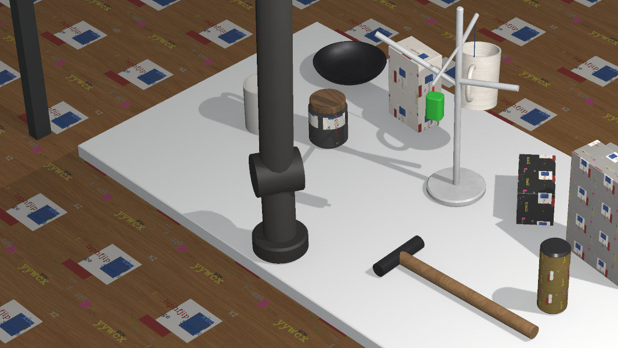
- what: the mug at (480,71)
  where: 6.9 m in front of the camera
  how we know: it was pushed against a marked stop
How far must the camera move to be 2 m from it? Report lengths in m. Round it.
4.9
